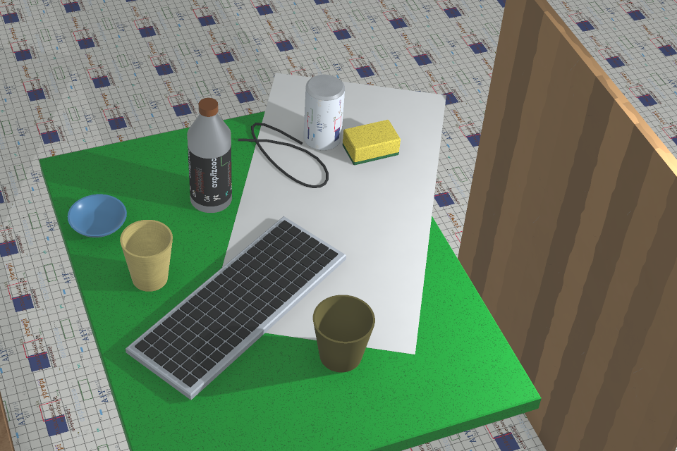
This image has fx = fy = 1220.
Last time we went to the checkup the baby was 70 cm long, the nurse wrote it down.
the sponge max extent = 10 cm
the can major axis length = 13 cm
